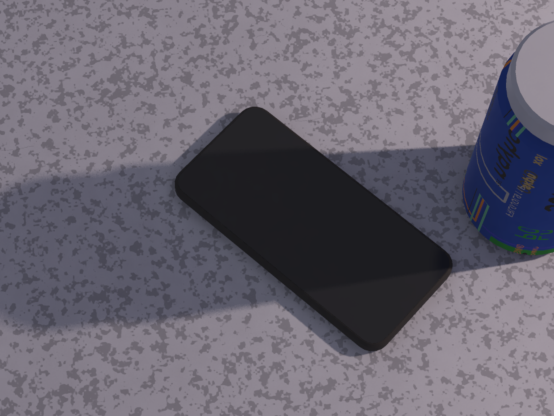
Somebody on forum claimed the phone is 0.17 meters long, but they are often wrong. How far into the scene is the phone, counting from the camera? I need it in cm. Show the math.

True size: about 14.7 cm
Edge pixels: (211, 141), (417, 310)
Size in the image = sqrt((417 - 211)^2 + (310 - 141)^2) = 266 px
Focal length: about 1470 px
Distance = focal length * true size / size in the image = 1470 * 14.7 / 266 = 81.2 cm
